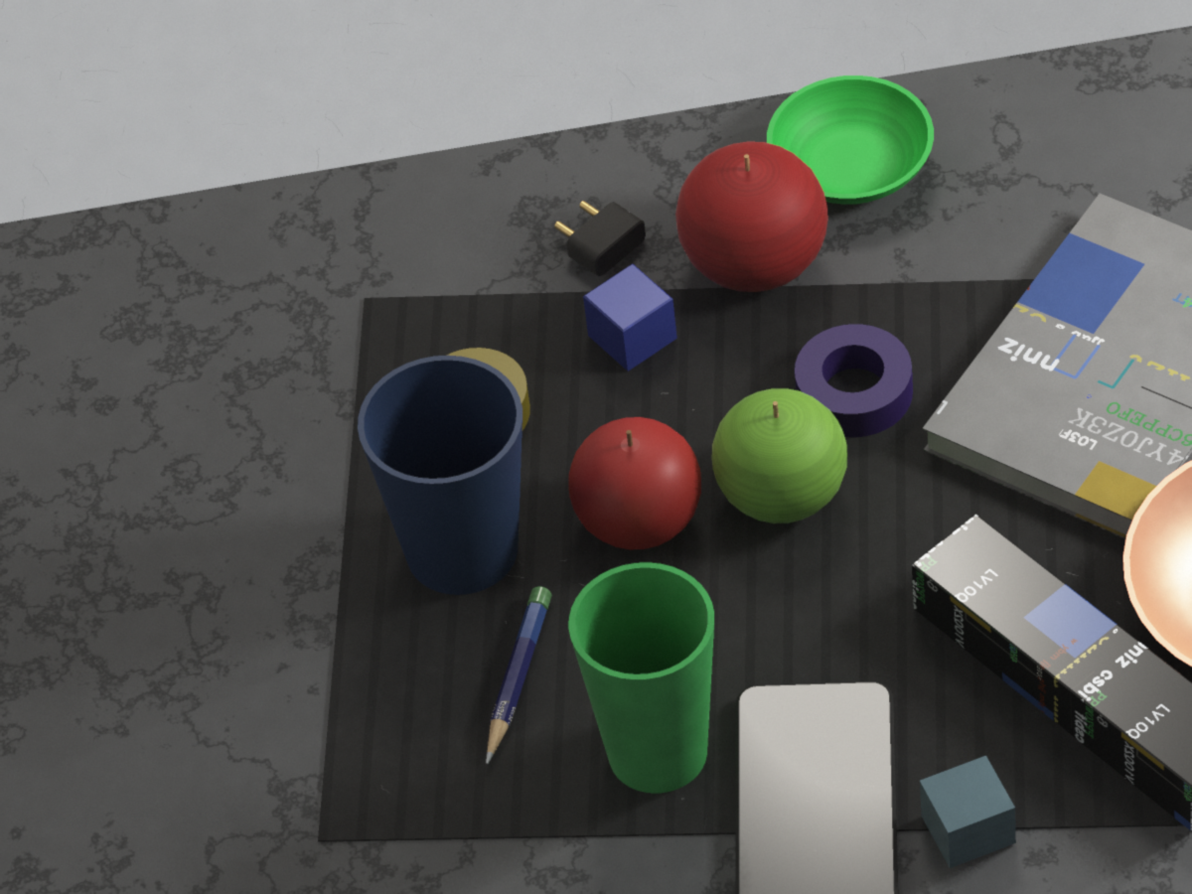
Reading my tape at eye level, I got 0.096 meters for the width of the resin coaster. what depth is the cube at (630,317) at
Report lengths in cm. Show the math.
True size ≈ 4.7 cm
Opposite edges: (594, 341), (665, 293)
Size in the image = √((665 - 594)² + (341 - 293)²) = 86 px
Focal length ≈ 4780 px
Distance = focal length · true size / size in the image = 4780 · 4.7 / 86 = 261.2 cm
